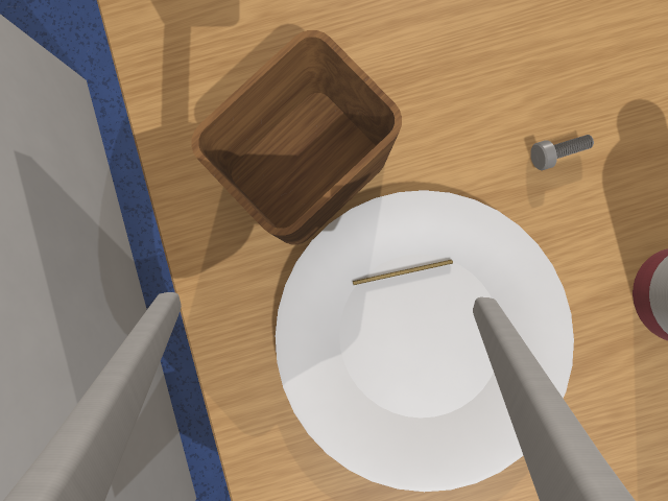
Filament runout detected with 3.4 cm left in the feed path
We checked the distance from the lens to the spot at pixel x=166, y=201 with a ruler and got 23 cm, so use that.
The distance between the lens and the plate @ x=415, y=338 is 22.2 cm.
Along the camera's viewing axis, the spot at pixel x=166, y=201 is 23 cm out.
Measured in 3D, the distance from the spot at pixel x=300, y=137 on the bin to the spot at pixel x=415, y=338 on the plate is 12.9 cm.
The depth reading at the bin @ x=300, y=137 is 22.9 cm.
